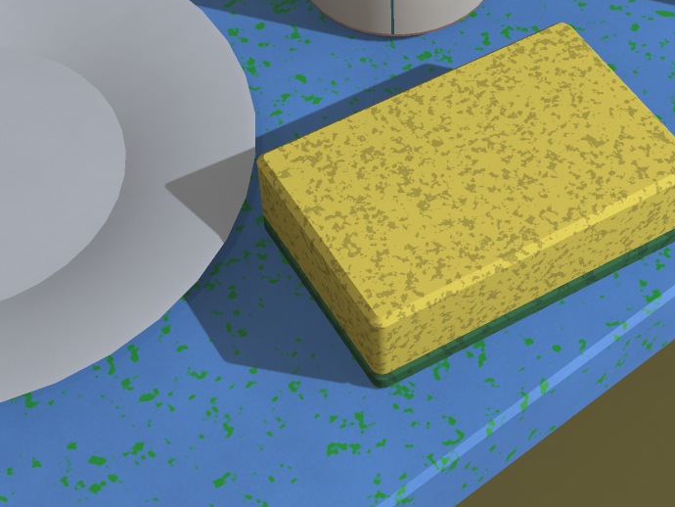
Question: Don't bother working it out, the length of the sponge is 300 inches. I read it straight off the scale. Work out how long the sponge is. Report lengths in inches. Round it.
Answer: 300 inches can't be right. It looks like about 4 inches.

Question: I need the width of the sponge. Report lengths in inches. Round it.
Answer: 3 inches

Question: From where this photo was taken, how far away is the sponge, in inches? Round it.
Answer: 18 inches

